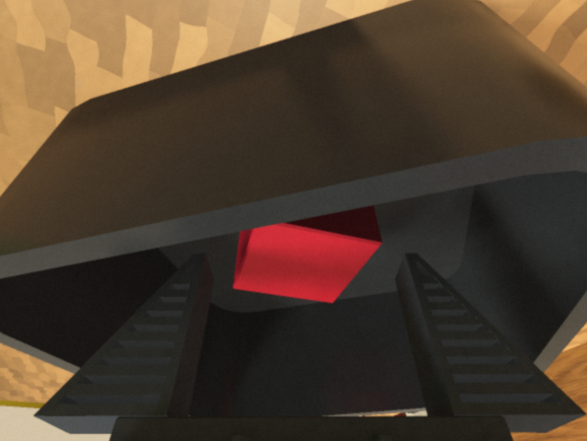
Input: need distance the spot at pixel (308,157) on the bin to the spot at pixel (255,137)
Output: Roughly 18 mm.
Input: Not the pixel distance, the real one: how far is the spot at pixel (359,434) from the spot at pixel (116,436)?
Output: Roughly 58 mm.
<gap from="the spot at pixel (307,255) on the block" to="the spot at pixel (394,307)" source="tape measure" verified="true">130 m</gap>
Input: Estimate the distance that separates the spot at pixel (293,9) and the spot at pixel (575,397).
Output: Roughly 630 mm.
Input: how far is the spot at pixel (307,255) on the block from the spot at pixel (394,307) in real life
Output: I think there's been a mix-up: it looks like 134 mm, not 130 m.
